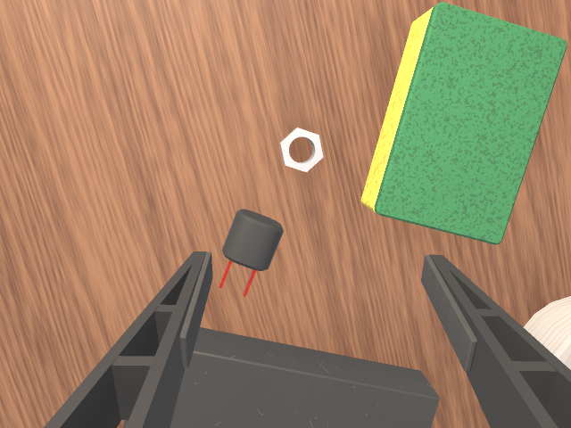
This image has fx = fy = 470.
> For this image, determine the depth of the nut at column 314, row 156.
232 millimeters
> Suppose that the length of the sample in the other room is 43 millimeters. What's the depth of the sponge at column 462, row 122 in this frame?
210 millimeters
